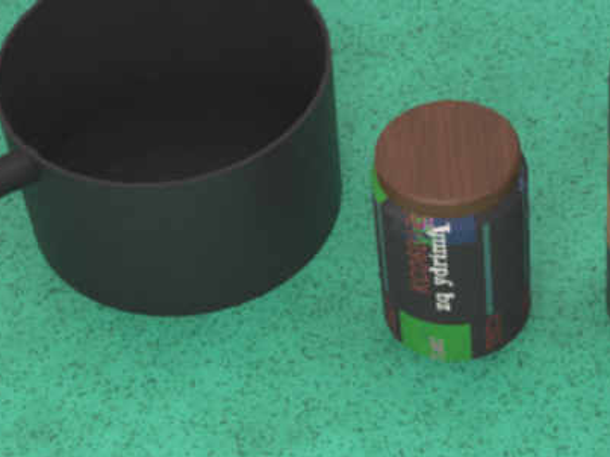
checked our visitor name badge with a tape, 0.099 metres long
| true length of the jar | 0.15 metres |
